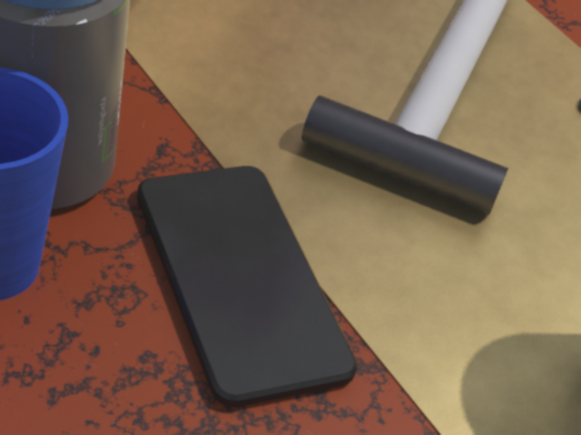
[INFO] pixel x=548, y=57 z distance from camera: 777 millimeters
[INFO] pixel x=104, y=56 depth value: 556 millimeters
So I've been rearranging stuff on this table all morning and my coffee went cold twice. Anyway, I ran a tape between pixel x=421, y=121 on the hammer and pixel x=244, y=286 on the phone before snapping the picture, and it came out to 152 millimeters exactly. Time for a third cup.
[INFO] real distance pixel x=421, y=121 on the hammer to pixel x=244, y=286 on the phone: 152 millimeters
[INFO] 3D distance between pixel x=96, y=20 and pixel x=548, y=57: 347 millimeters
